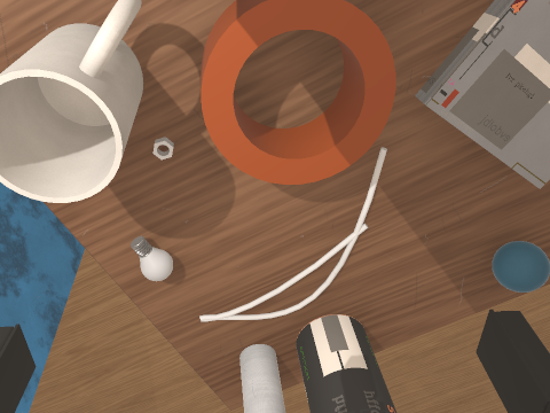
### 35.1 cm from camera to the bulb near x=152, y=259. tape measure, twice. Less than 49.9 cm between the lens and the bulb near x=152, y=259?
yes

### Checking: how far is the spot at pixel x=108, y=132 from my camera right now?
about 29.4 cm

